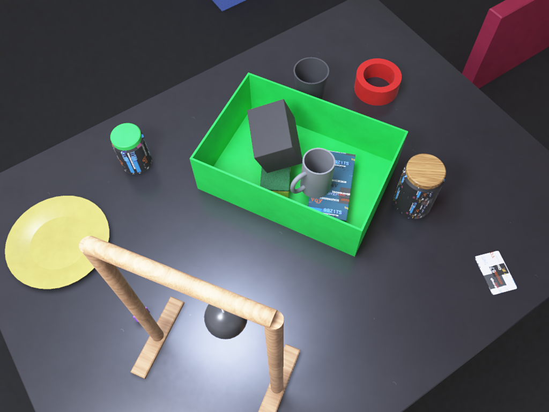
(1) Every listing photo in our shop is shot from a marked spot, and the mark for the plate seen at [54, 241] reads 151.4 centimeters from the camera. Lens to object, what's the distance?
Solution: It's 151.4 centimeters.
